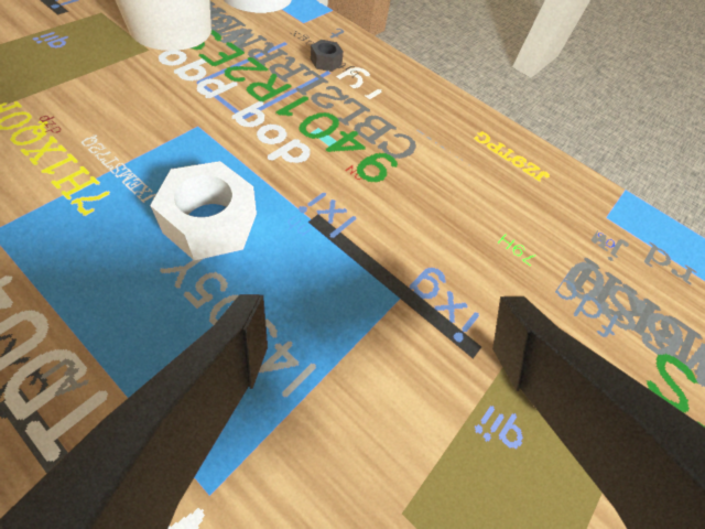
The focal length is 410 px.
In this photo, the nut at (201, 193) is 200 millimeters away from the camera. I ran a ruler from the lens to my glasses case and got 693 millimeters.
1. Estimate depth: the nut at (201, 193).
200 millimeters
